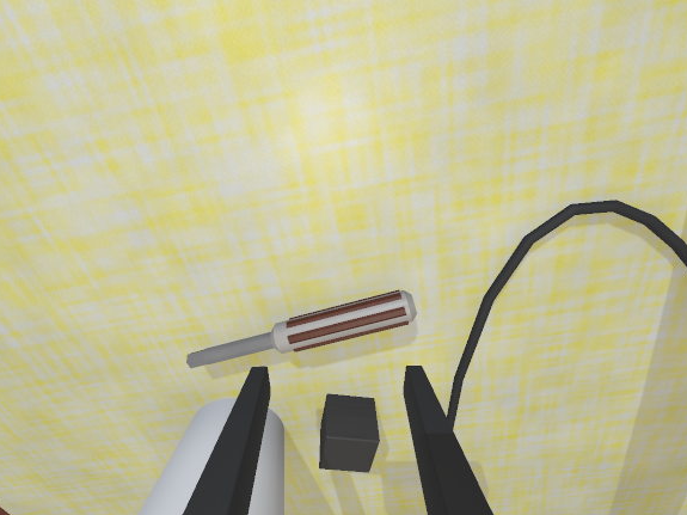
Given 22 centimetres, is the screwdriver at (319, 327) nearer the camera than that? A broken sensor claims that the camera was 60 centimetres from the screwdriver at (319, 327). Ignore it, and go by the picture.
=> Yes.
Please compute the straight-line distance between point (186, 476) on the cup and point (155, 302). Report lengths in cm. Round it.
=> It's about 9 centimetres.
